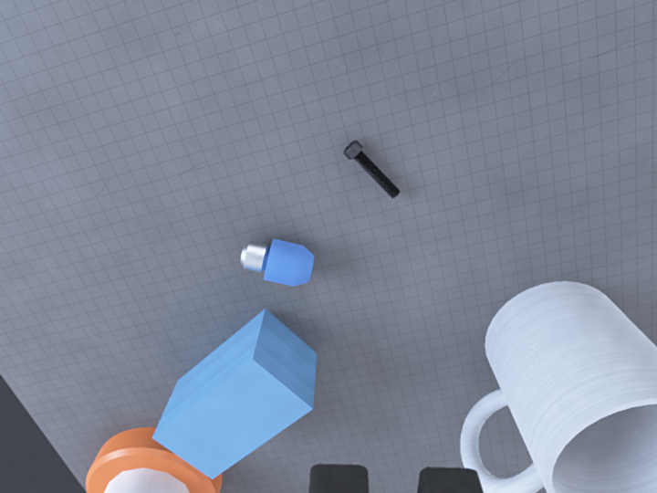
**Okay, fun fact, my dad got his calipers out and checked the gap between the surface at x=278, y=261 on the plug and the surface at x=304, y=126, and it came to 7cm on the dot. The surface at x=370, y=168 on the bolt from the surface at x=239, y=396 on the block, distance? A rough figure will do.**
I get 14cm.

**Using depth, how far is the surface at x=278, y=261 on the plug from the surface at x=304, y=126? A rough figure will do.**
7cm, as you mentioned.

